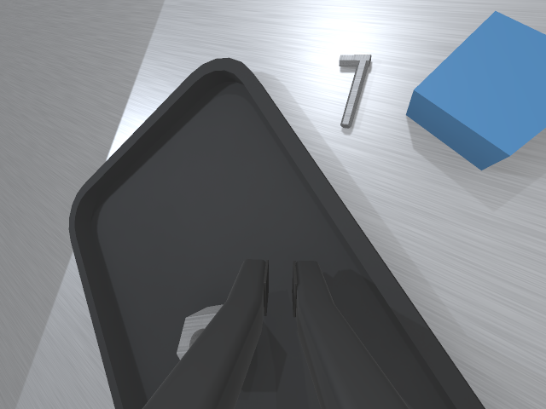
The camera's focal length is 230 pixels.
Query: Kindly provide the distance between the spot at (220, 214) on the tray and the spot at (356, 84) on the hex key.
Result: 3.8 inches
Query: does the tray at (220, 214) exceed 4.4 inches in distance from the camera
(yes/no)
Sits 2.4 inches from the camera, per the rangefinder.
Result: No
